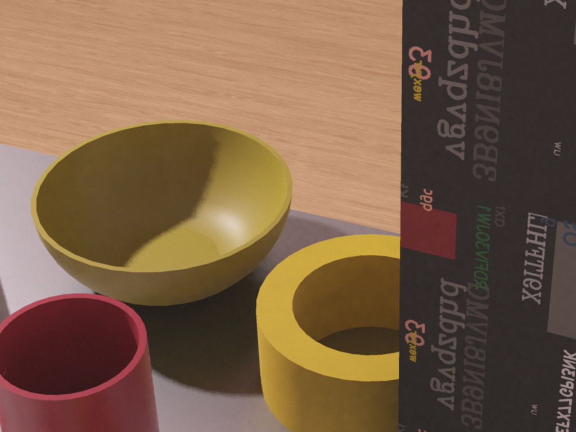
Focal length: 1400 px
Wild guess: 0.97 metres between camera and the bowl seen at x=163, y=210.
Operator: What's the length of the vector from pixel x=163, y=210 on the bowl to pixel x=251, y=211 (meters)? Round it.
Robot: 0.06 metres
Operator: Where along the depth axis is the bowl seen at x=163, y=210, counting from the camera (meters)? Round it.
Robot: 0.82 metres
